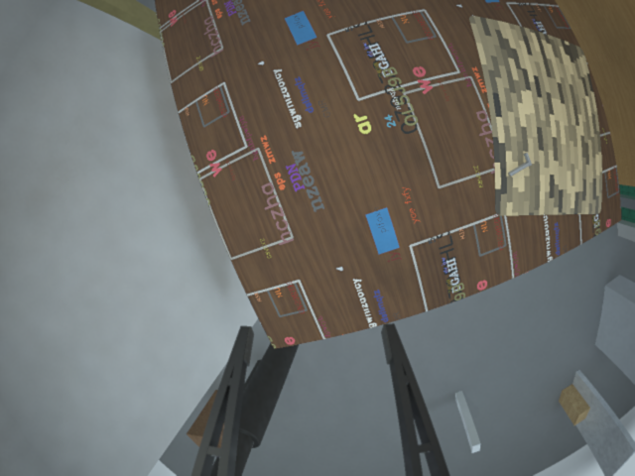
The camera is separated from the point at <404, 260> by 31 cm.
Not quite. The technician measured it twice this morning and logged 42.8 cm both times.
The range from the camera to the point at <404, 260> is 42.8 cm.
